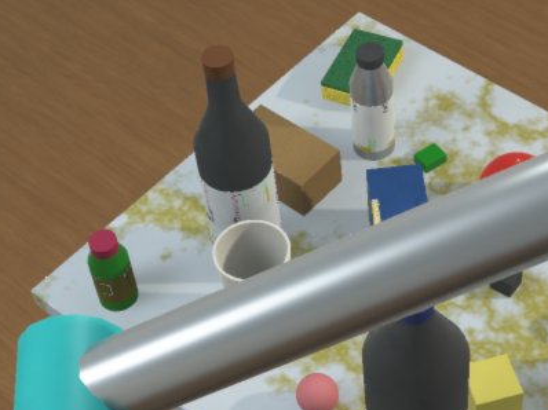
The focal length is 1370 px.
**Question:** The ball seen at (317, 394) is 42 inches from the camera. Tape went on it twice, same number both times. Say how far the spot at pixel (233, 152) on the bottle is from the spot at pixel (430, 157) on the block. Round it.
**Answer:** ~10 inches

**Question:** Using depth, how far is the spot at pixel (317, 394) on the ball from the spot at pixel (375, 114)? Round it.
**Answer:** ~11 inches

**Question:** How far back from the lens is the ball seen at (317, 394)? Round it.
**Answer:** 42 inches

